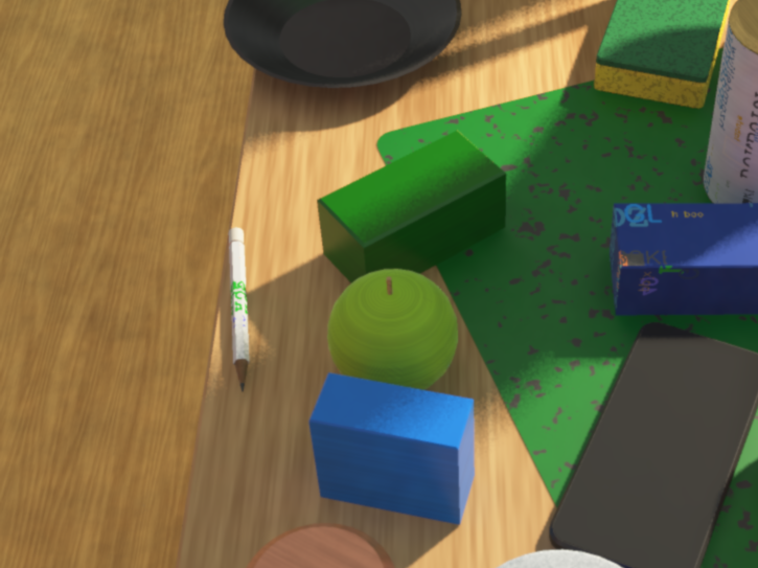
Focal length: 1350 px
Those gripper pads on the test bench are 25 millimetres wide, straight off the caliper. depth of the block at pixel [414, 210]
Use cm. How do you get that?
Actual size ≈ 10.4 cm
Edges: (327, 257), (502, 169)
Size in the image = √((502 - 327)² + (257 - 169)²) = 196 px
Depth = focal length × actual size / size in the image = 1350 × 10.4 / 196 = 71.6 cm
